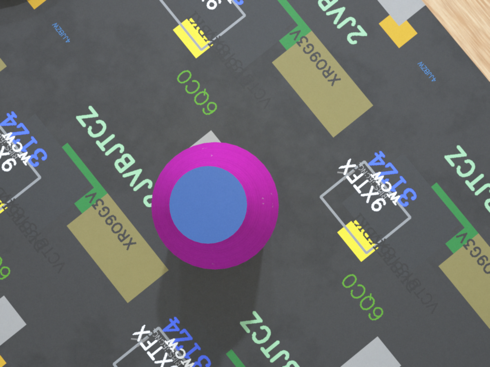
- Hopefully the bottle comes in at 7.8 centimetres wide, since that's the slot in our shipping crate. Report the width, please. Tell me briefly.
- My estimate is 5.9 centimetres.
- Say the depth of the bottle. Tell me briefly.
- I'd estimate 21 centimetres.
